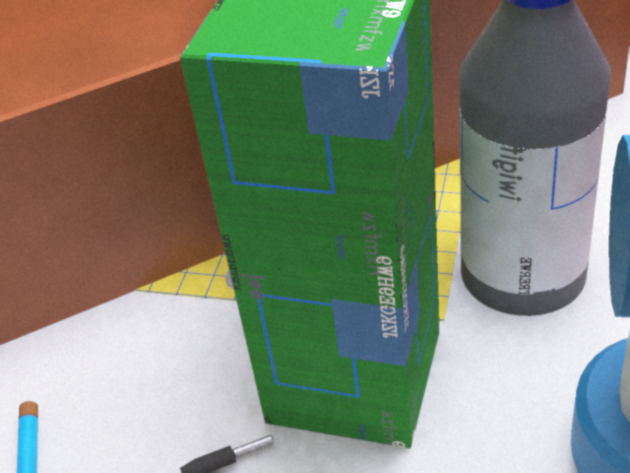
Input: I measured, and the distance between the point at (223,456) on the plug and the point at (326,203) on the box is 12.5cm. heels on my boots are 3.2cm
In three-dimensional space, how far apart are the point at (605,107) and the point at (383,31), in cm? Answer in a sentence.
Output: In the real scene, the point at (605,107) and the point at (383,31) are separated by 12.5cm, point to point.
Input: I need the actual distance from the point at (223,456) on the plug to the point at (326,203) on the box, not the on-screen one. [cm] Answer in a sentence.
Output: The straight-line distance between the point at (223,456) on the plug and the point at (326,203) on the box is 12.5cm.
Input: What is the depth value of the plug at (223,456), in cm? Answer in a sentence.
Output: The distance between the lens and the plug at (223,456) is 36.7cm.
